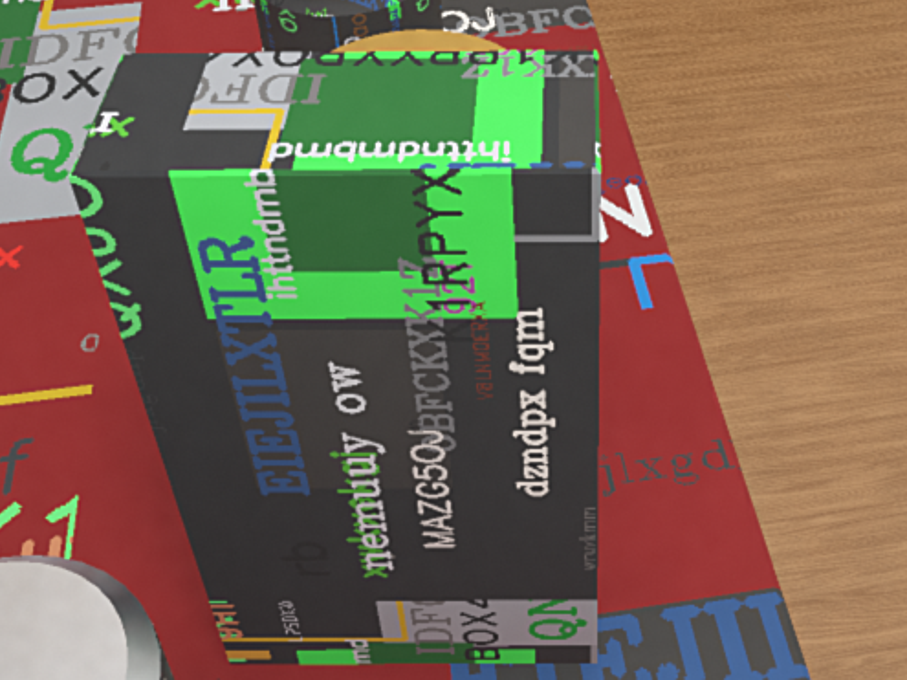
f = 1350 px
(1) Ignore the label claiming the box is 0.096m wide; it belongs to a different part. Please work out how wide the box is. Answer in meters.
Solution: 0.095
